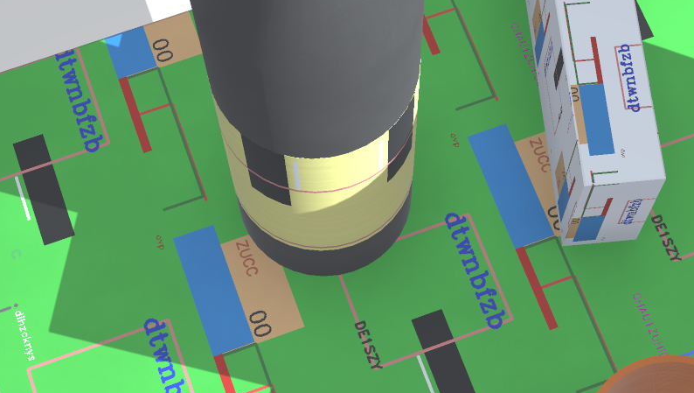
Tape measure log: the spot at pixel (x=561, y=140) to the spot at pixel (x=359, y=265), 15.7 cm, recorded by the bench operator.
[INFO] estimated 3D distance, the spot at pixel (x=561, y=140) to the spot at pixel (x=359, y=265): 15.7 cm
